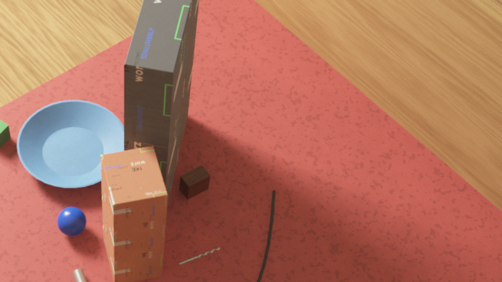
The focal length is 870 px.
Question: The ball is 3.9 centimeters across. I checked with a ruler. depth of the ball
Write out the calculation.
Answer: Real size ≈ 3.9 cm (as stated)
Opposite edges: (58, 215), (84, 228)
Size in pixels = √((84 − 58)² + (228 − 215)²) = 29 px
Depth = focal length × real size ÷ size in pixels = 870 × 3.9 ÷ 29 = 117.0 cm
